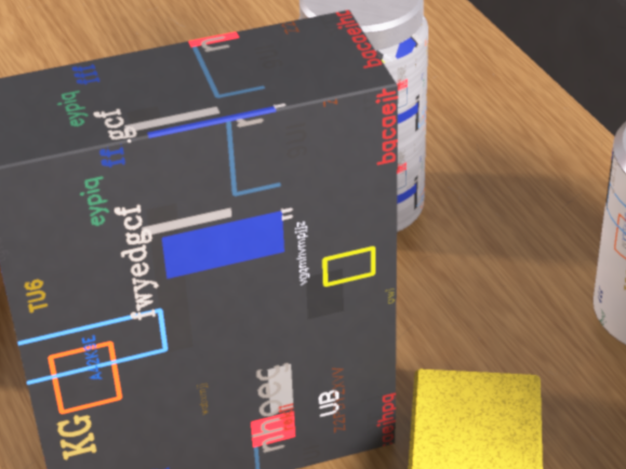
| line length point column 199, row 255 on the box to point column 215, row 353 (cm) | 5.7 |
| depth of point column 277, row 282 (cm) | 61.5 |
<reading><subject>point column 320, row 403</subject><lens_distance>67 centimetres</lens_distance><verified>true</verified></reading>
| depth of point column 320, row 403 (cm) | 67 |
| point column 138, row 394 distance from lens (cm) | 63.1 |
